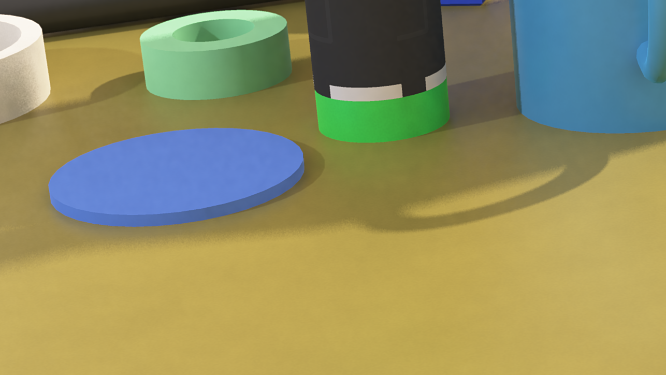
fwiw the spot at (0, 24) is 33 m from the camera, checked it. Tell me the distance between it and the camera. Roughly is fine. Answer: It looks closer to 33 inches, so I'd double-check that 33 m.
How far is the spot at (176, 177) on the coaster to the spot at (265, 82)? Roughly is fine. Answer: Roughly 4 inches.
